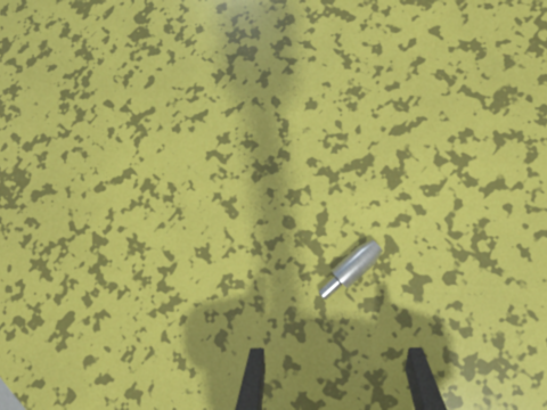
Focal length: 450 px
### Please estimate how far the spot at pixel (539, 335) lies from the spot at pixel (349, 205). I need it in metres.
0.098 m

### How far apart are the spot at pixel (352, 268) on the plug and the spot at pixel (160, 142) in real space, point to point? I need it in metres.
0.123 m

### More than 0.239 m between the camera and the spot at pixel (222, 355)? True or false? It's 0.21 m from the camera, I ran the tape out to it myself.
False

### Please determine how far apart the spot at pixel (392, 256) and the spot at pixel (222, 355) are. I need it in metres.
0.091 m

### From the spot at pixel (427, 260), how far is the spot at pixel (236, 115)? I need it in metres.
0.122 m

